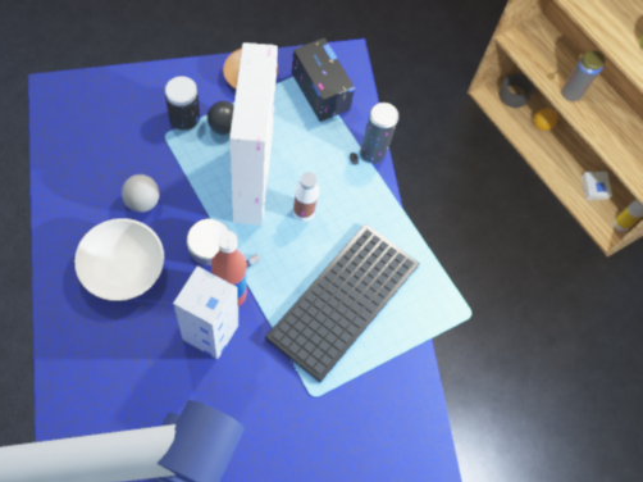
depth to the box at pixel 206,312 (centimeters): 116
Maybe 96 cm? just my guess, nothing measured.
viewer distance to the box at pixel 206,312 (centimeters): 116
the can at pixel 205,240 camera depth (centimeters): 137
